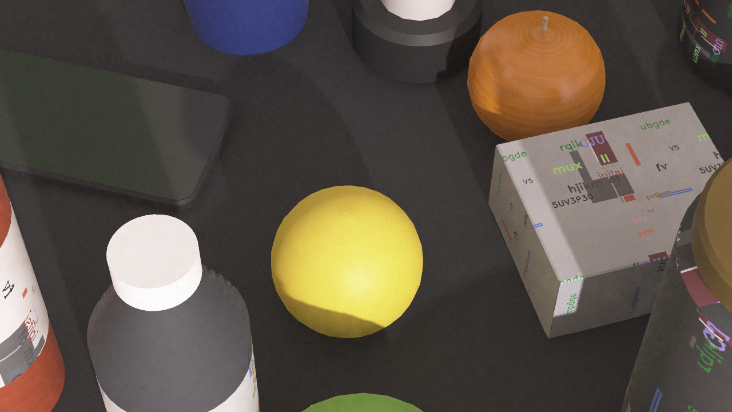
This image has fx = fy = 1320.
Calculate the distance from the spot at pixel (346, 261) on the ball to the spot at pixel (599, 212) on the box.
about 118 mm
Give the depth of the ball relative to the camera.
about 547 mm
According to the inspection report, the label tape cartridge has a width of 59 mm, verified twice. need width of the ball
about 65 mm
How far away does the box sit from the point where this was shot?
about 582 mm
